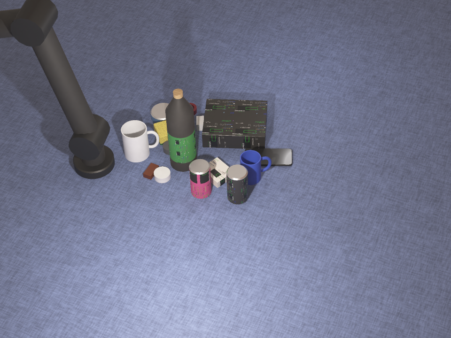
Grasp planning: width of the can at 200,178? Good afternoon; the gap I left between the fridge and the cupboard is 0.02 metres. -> Around 0.06 metres across.
